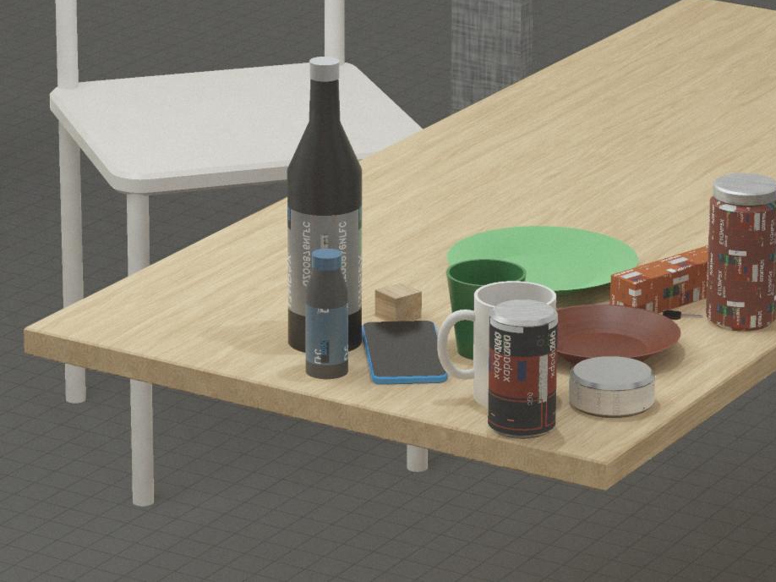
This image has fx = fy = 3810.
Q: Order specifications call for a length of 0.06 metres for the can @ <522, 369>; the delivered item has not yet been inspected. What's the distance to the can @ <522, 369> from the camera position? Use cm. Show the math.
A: Actual span ≈ 13.4 cm
Opposite edges: (521, 438), (524, 299)
Apparent span = √((524 - 521)² + (438 - 299)²) = 139 px
Distance = focal length × actual span / apparent span = 3810 × 13.4 / 139 = 367.3 cm
